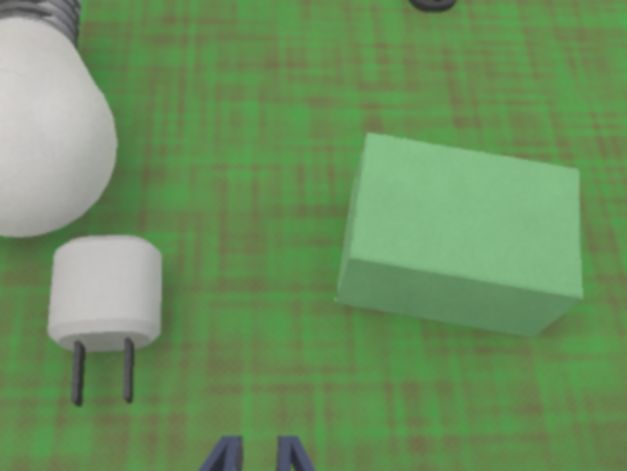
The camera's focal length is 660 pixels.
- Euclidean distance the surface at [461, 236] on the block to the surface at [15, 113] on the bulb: 113mm
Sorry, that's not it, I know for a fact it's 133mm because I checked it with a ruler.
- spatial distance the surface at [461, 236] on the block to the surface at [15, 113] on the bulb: 133mm
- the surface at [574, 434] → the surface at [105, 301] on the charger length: 155mm
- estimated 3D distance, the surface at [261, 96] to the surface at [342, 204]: 57mm
